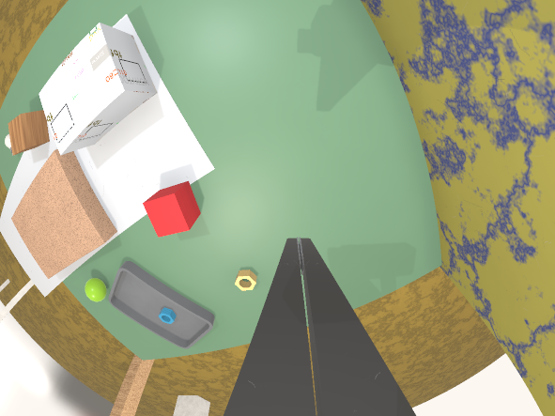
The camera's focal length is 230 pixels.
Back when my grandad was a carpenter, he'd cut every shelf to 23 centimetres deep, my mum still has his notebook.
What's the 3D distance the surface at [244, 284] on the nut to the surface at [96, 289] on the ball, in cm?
26.5 cm
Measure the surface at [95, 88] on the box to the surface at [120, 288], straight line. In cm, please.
32.5 cm
